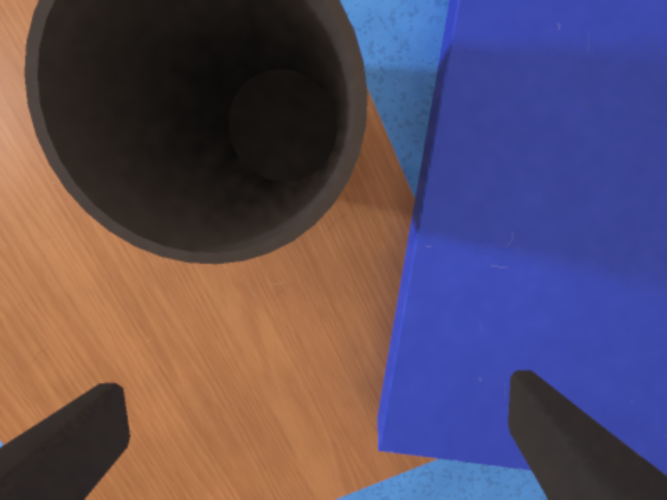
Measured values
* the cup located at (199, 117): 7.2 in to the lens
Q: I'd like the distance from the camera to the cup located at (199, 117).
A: 7.2 in
